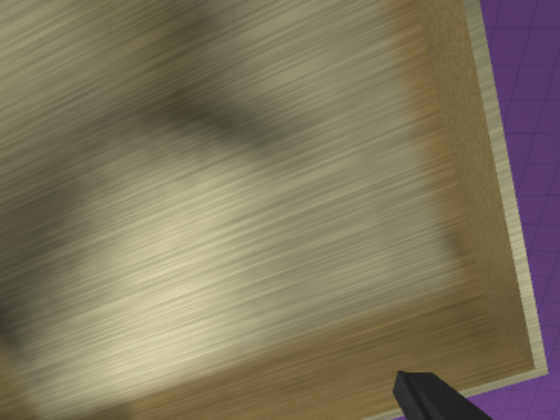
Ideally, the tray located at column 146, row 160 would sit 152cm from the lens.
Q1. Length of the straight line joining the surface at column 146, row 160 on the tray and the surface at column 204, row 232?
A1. 4cm.

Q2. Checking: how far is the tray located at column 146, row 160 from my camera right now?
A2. 21cm.

